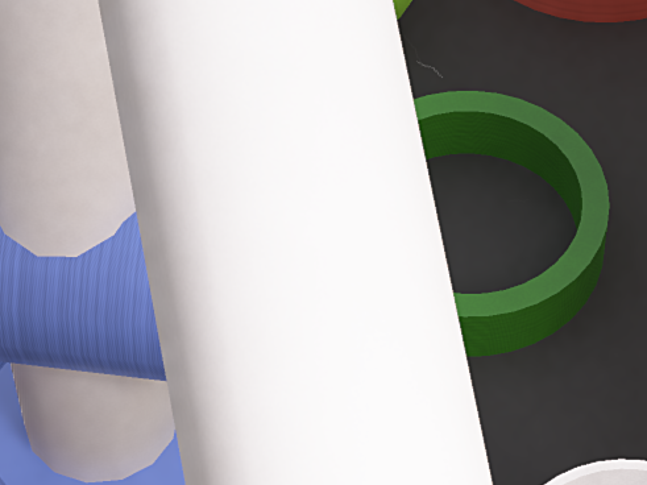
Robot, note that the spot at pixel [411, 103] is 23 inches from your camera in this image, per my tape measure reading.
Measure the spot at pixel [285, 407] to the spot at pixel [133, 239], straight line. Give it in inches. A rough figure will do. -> 17
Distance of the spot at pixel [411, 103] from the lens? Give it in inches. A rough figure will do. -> 23
